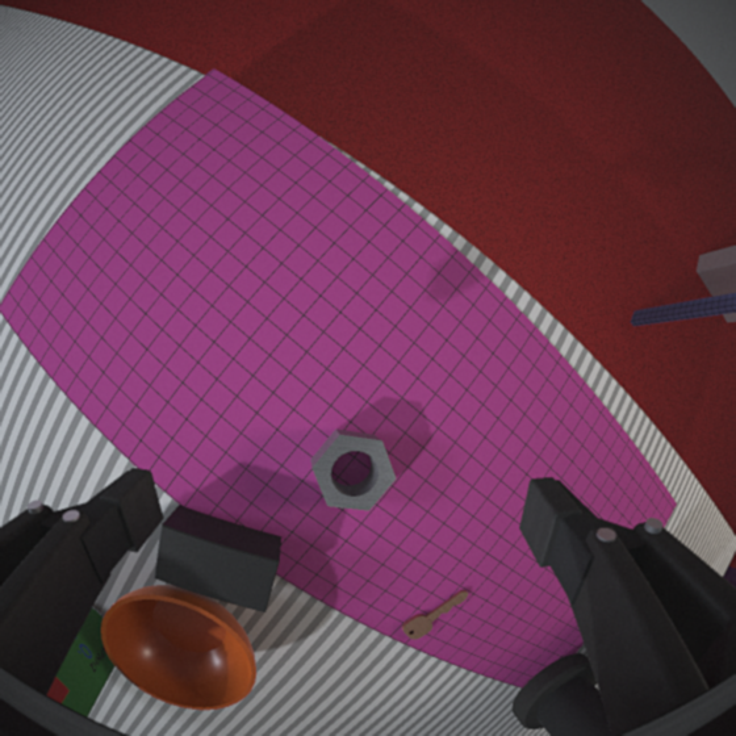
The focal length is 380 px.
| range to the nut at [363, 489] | 0.197 metres |
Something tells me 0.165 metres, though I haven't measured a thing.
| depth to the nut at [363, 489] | 0.197 metres |
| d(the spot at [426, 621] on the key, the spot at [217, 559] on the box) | 0.145 metres |
